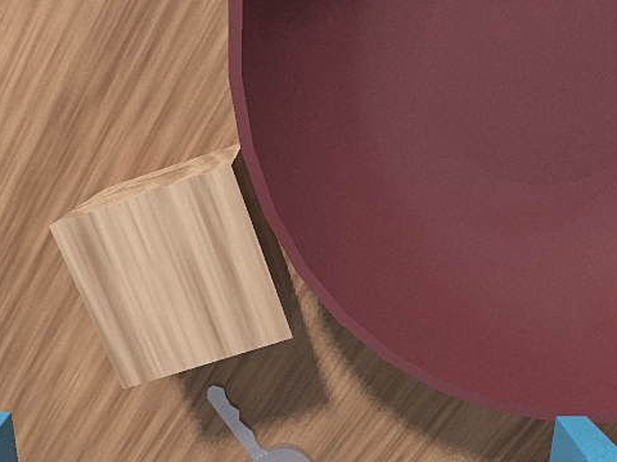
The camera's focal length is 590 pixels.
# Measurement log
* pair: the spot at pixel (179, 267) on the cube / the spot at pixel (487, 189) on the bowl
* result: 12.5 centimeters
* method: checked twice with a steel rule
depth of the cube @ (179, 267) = 18 centimeters
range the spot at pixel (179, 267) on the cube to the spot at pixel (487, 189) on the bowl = 12.5 centimeters
